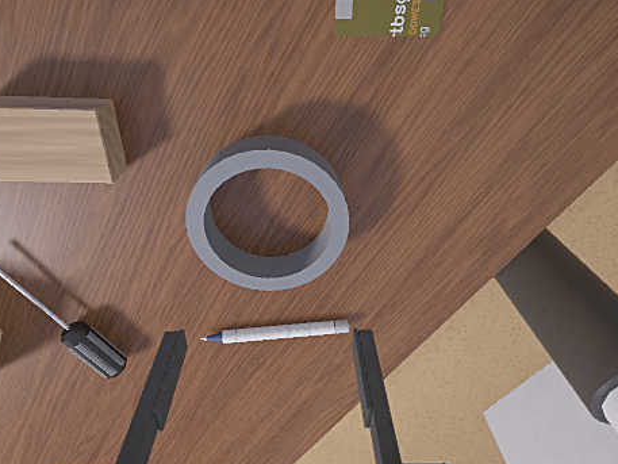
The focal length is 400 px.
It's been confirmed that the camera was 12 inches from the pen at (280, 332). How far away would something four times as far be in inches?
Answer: 48 inches
